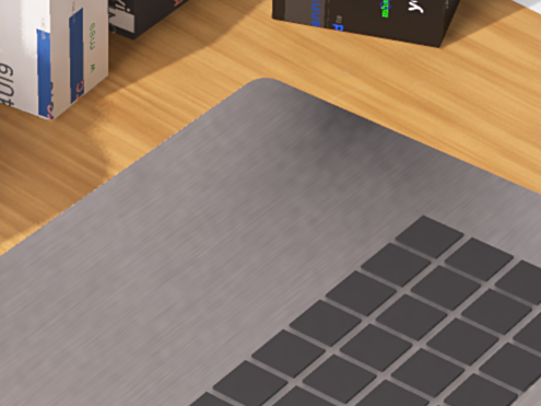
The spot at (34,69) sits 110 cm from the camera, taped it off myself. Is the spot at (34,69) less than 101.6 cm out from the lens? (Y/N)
N.

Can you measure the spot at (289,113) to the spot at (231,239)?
9.1 cm.

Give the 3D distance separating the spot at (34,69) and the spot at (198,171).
9.1 cm.

